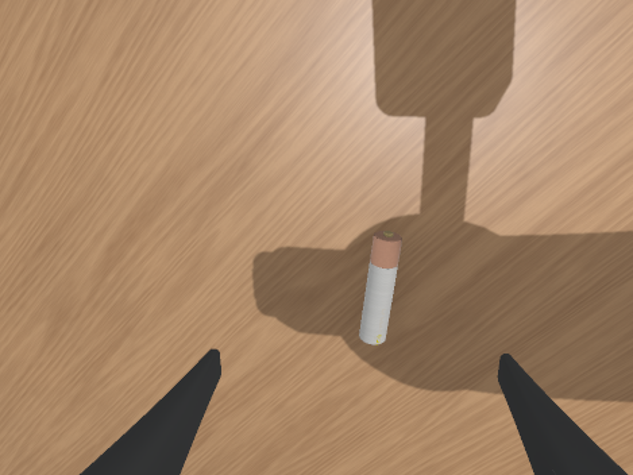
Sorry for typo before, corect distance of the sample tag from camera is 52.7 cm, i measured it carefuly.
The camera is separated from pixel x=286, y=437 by 22.4 cm.
